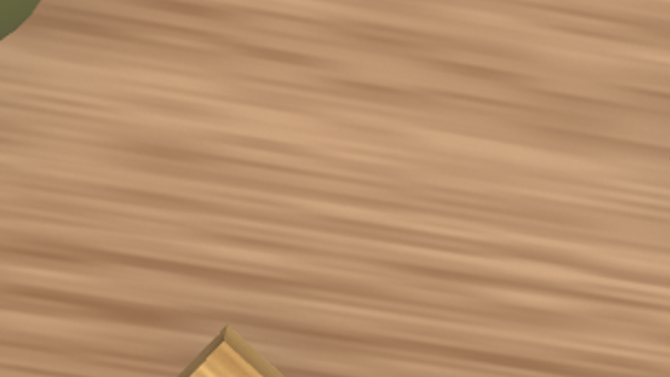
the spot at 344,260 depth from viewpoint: 256 mm
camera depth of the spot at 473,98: 255 mm
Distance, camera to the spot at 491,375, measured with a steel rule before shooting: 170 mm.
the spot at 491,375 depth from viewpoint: 170 mm
